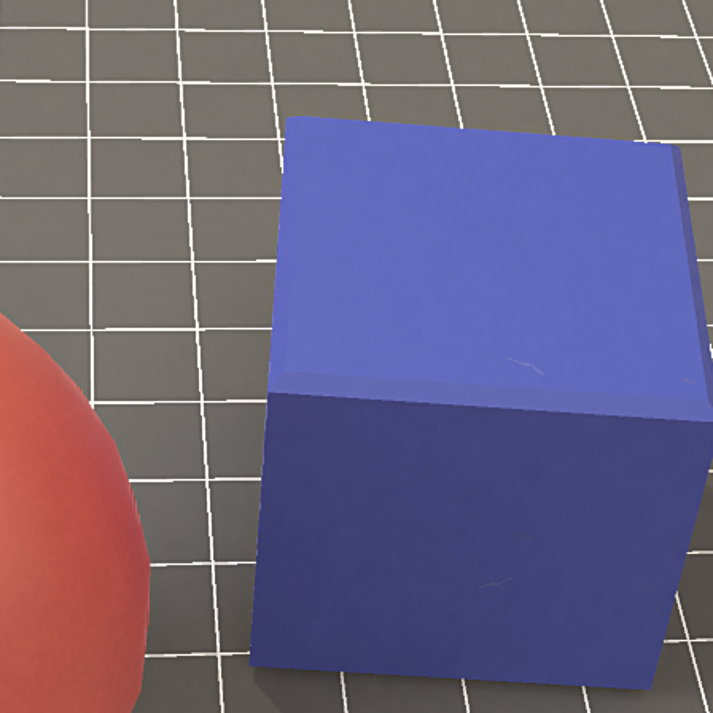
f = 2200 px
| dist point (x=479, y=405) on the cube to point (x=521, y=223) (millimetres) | 27 |
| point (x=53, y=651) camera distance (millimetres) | 183 |
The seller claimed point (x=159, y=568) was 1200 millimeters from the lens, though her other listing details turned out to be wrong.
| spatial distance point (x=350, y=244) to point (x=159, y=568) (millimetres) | 48 |
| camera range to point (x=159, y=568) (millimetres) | 248 |
